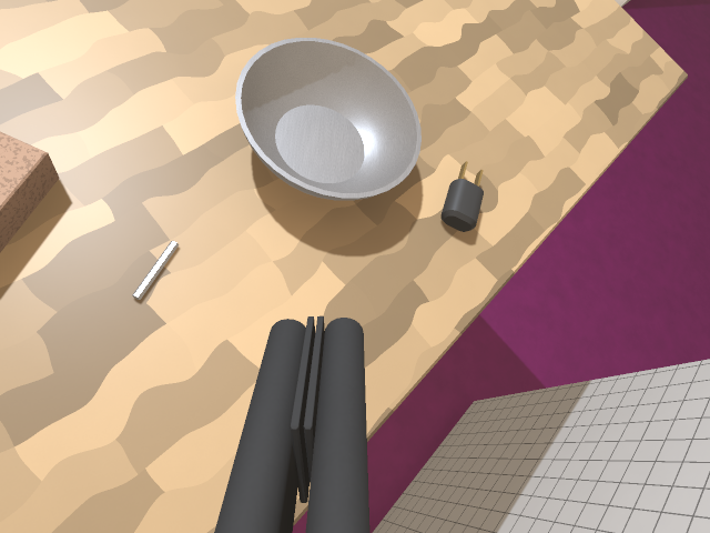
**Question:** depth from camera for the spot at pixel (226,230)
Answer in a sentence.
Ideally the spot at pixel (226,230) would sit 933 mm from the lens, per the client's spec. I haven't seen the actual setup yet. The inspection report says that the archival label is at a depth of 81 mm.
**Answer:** Along the camera's viewing axis, the spot at pixel (226,230) is 257 mm out.

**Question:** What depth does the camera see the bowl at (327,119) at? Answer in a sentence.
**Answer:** The bowl at (327,119) sits 304 mm from the camera.

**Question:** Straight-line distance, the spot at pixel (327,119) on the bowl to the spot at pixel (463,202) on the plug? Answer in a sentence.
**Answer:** The Euclidean distance from the spot at pixel (327,119) on the bowl to the spot at pixel (463,202) on the plug measures 105 mm.

